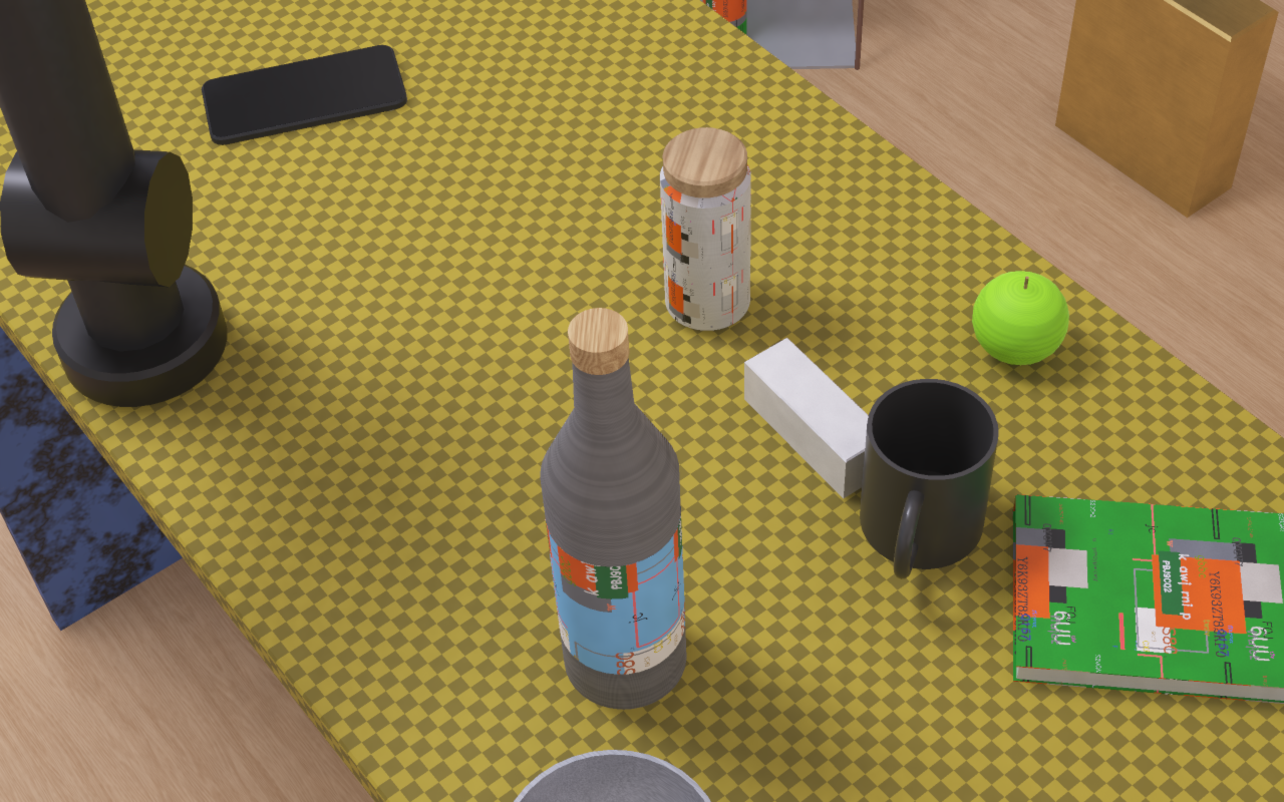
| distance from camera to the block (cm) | 125.8 |
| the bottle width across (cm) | 7.3 |
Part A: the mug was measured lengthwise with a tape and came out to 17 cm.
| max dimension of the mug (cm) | 17 |
